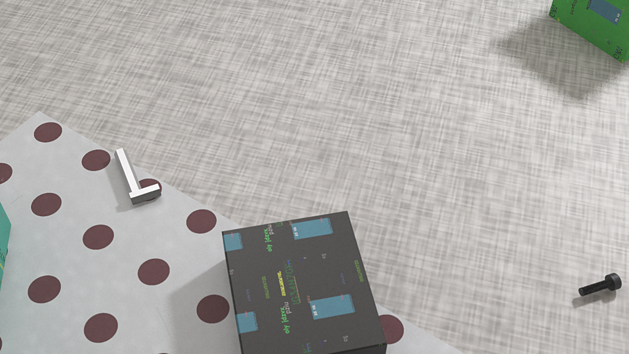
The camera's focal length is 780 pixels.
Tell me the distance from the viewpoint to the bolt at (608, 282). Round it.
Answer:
44 cm
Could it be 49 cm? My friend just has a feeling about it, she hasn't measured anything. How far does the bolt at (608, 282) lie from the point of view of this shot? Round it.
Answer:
44 cm
